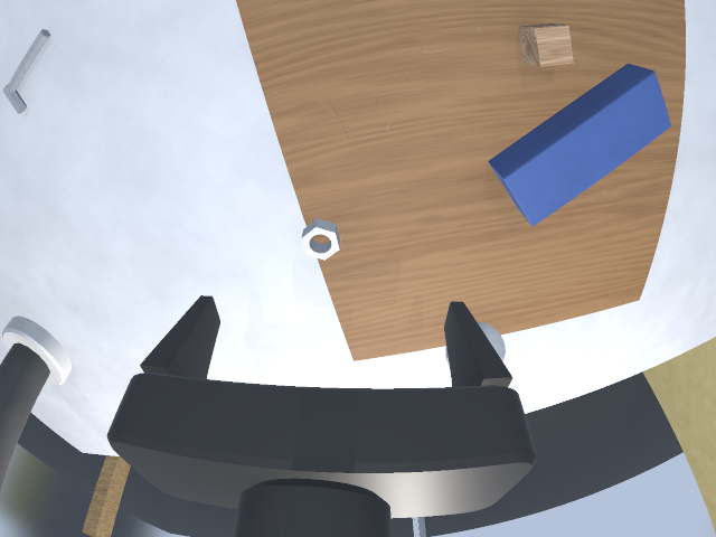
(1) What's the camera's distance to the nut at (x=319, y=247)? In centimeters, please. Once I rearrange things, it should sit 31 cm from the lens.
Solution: 20.8 centimeters
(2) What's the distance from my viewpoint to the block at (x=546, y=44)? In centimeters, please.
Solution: 12.6 centimeters
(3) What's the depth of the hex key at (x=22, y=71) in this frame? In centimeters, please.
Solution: 12.6 centimeters
